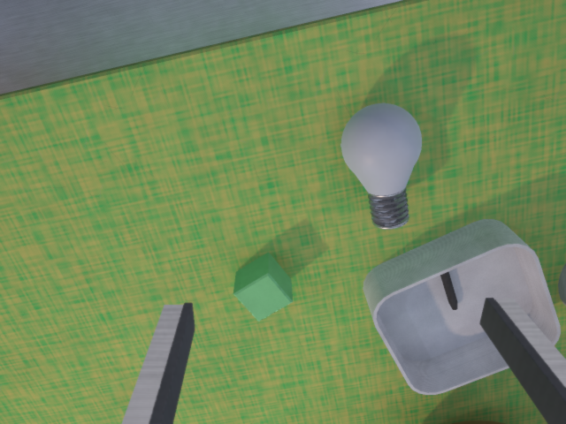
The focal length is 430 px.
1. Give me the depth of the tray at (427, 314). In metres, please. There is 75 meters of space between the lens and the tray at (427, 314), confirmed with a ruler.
That 75 meters doesn't fit this picture. I'd estimate 0.365 meters.
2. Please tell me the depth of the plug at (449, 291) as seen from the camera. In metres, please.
0.346 meters
